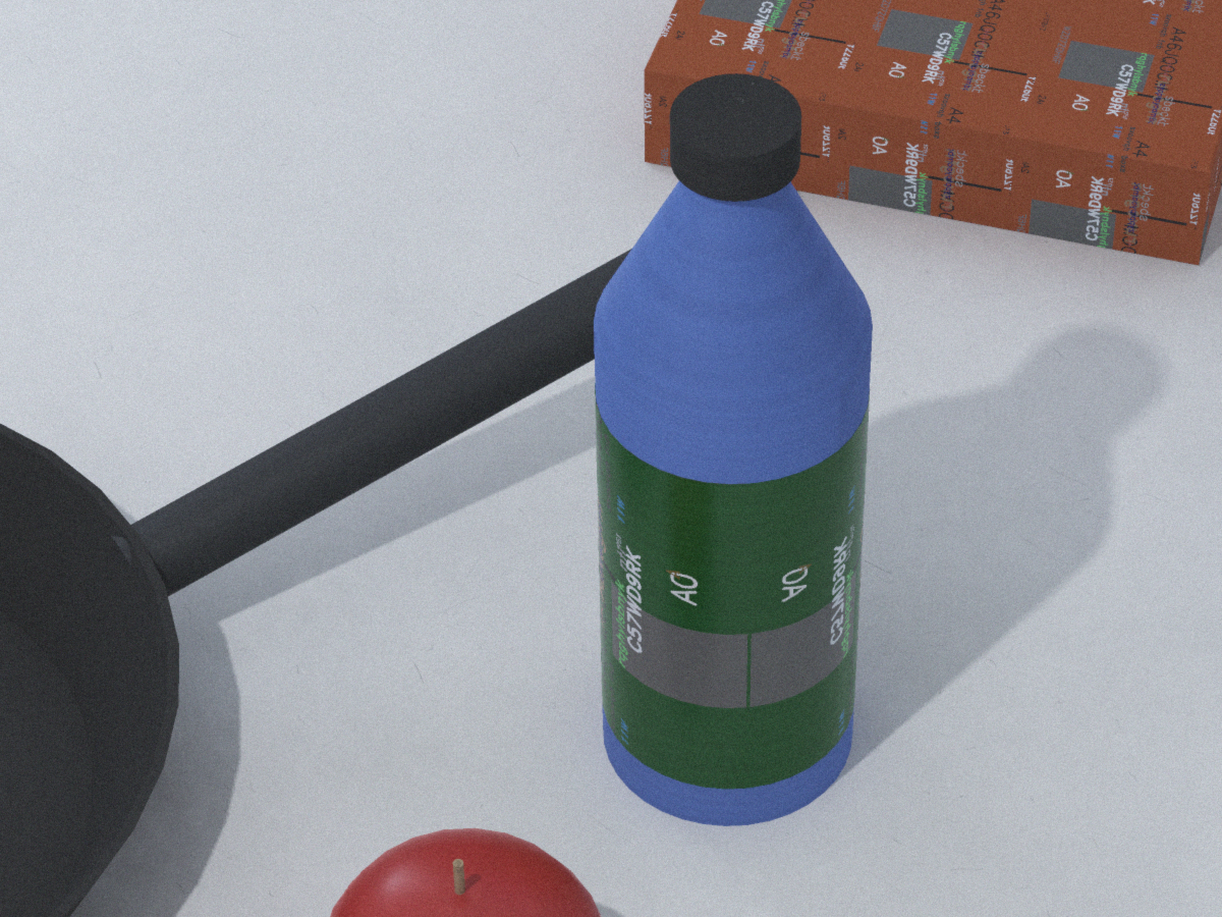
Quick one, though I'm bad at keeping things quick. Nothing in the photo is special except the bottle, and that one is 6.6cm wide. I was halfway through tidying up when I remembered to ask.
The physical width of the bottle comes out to 6.6cm.
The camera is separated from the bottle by 88.3cm.
